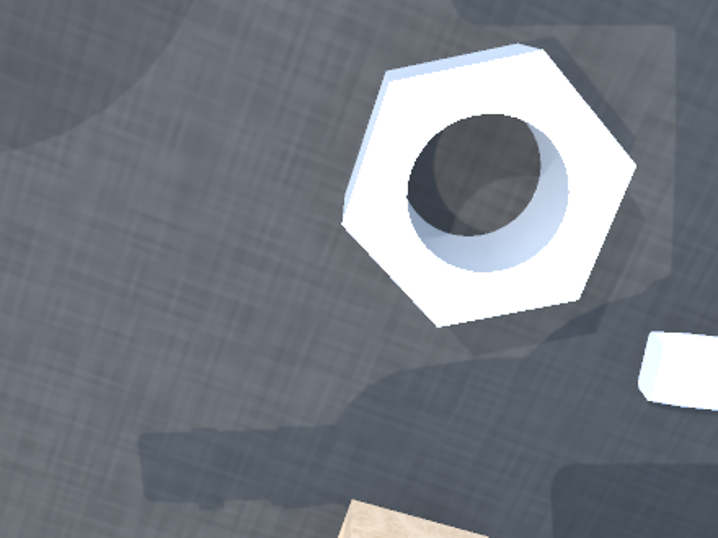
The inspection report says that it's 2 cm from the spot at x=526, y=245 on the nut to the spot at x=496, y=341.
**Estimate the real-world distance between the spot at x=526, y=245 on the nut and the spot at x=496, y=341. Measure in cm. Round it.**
2

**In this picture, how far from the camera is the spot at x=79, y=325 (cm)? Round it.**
11

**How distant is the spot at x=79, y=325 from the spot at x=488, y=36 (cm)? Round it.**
7

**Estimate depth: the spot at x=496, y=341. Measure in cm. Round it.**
11

